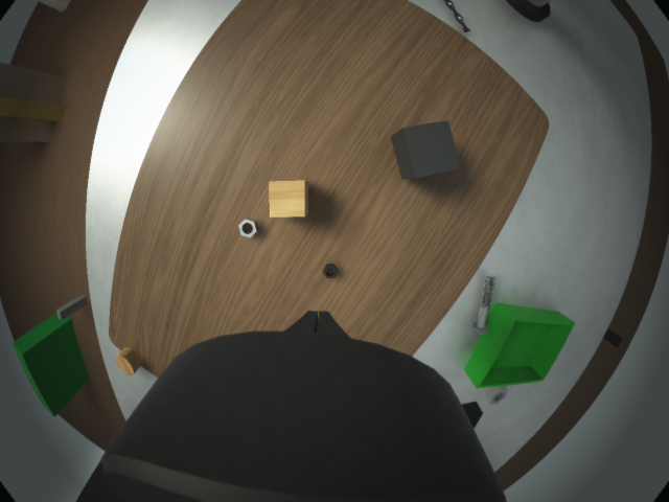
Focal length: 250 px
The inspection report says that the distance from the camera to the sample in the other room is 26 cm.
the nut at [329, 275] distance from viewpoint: 24.3 cm
